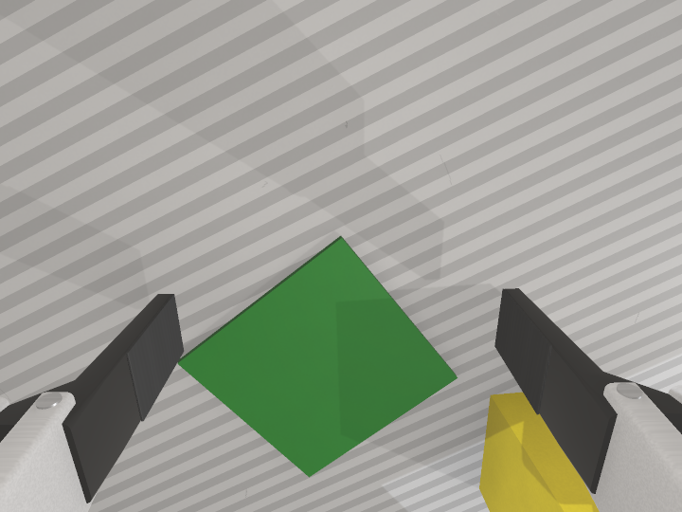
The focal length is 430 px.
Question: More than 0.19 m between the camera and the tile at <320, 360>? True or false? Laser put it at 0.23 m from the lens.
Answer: true

